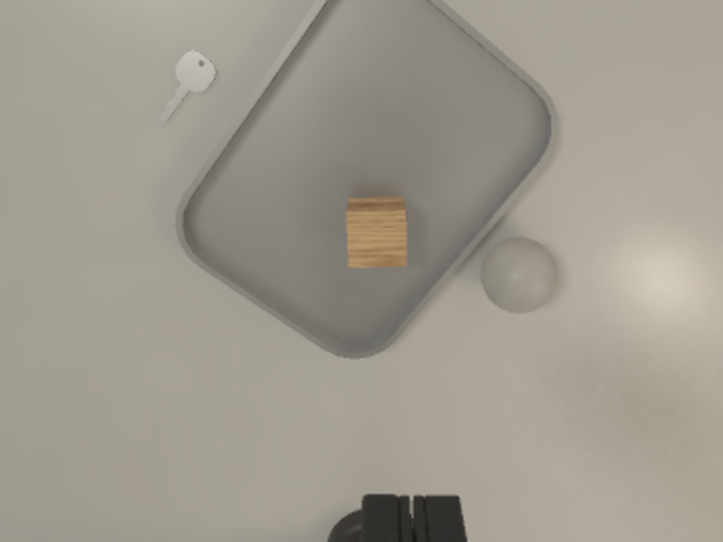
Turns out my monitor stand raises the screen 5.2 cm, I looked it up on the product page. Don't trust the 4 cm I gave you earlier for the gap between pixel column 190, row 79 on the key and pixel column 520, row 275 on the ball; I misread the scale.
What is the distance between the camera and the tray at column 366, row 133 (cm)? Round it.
~40 cm.

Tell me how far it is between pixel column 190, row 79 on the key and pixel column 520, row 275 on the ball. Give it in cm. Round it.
~26 cm.

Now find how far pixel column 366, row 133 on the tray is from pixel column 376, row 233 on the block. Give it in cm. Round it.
~7 cm.

